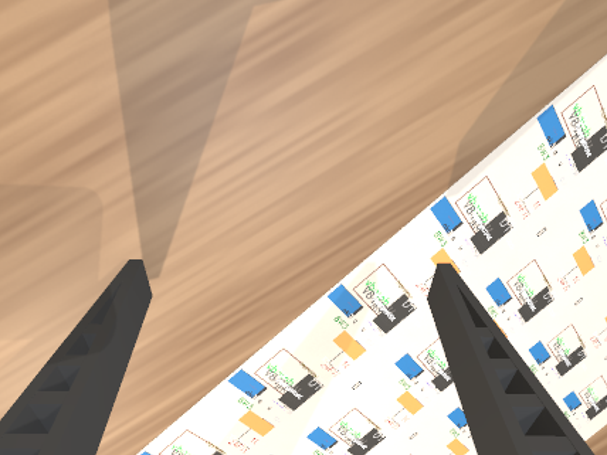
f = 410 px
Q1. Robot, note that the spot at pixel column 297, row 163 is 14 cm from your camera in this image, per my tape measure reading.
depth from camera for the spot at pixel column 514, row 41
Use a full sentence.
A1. The distance between the lens and the spot at pixel column 514, row 41 is 14.4 cm.

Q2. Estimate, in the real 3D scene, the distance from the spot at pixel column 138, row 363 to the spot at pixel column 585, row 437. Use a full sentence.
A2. The 3D distance between the spot at pixel column 138, row 363 and the spot at pixel column 585, row 437 comes to 26.7 cm.

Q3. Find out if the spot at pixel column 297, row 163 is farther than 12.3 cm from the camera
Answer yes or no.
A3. Yes.

